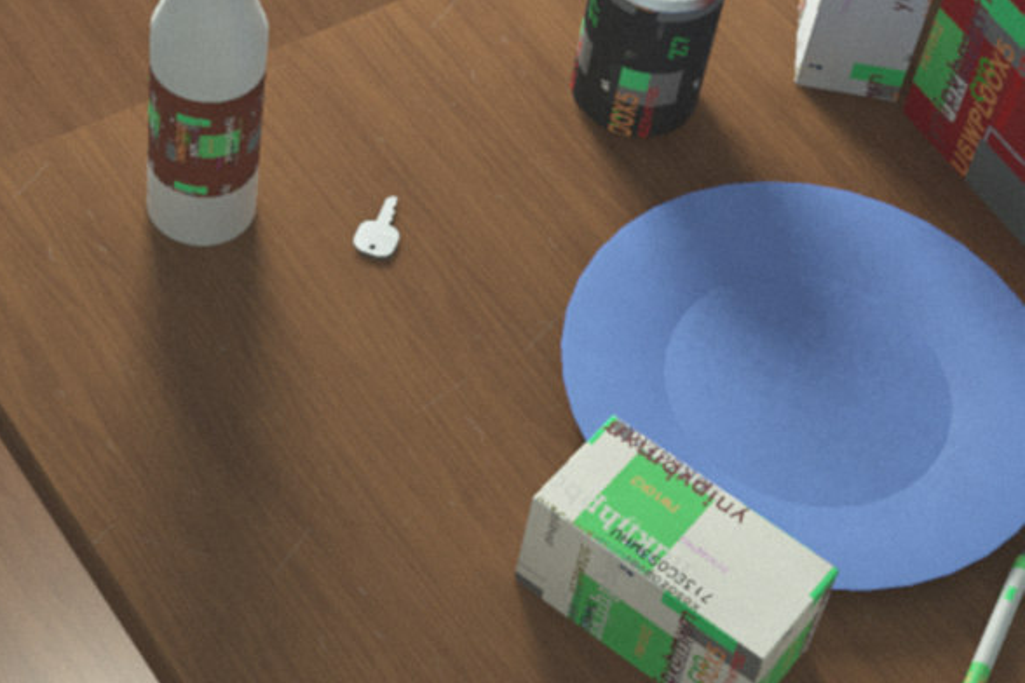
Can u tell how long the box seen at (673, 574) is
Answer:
Approximately 6in
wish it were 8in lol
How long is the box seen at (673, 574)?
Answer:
Approximately 6in
